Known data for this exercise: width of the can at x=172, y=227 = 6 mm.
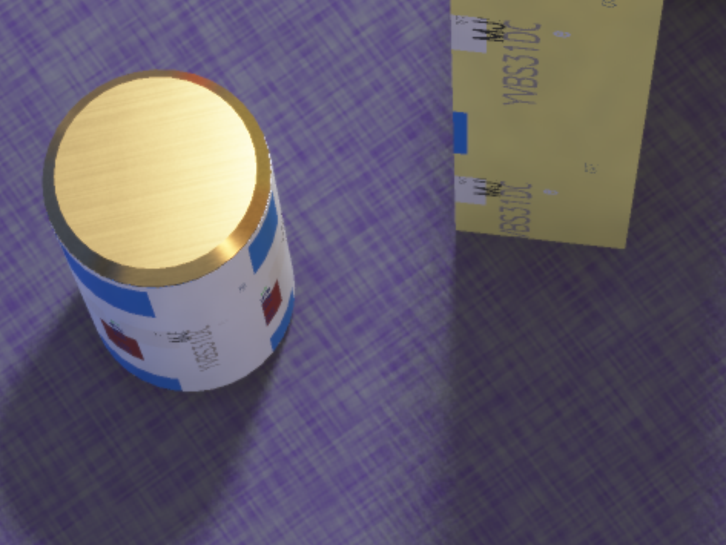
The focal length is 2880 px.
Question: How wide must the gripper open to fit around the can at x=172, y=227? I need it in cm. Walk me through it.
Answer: 6 mm can't be right, so I'll go by the picture.
Distance from the camera ≈ 82.2 cm
Endpoints: (68, 262), (278, 199)
Size in pixels = sqrt((278 - 68)^2 + (262 - 199)^2) = 219 px
Actual size = distance from the camera * size in pixels / focal length = 82.2 * 219 / 2880 = 6.3 cm
